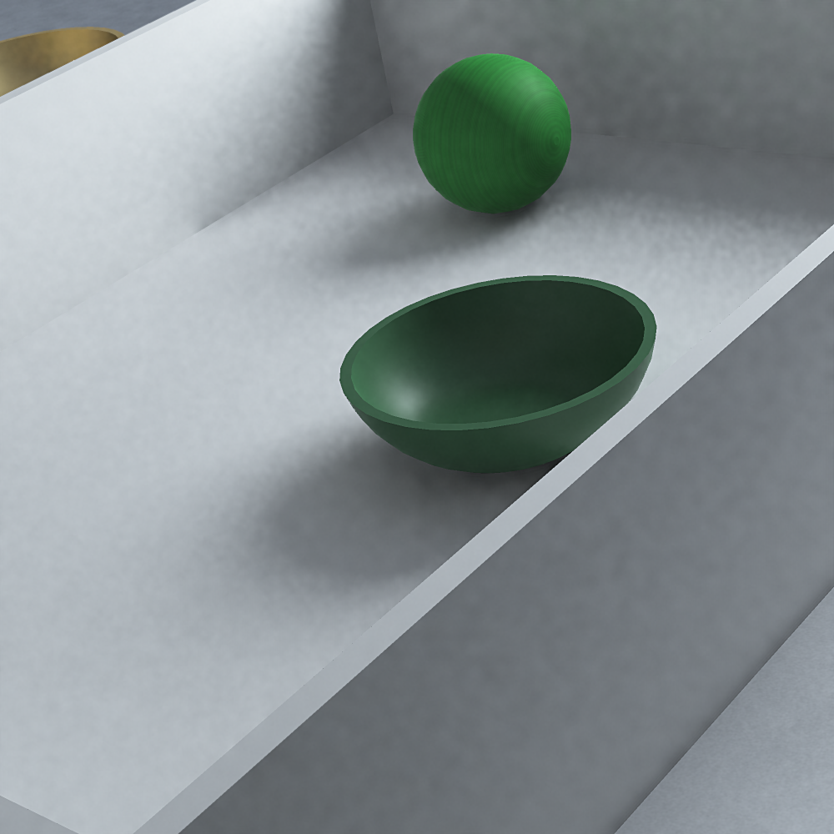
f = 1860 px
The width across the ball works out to 5 cm.
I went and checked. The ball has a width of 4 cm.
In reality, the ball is 4 cm wide.
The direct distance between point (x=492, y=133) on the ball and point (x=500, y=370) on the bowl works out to 9 cm.
